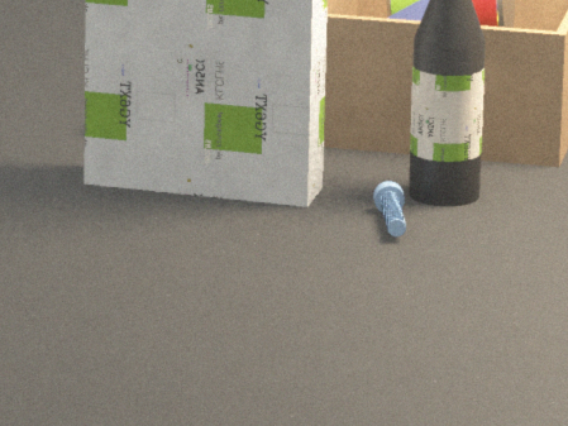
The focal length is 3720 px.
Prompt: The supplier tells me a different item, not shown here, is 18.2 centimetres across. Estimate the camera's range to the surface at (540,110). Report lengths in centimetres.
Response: 324 centimeters

